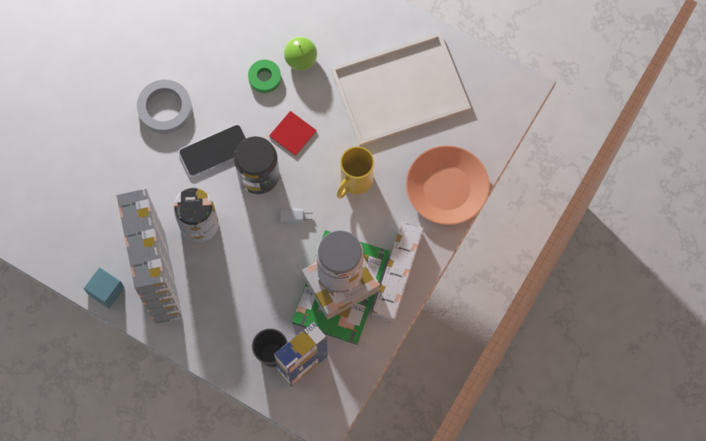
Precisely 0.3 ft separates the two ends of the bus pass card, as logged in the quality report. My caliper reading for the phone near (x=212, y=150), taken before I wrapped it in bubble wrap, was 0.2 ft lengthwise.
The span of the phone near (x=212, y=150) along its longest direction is 0.2 ft.
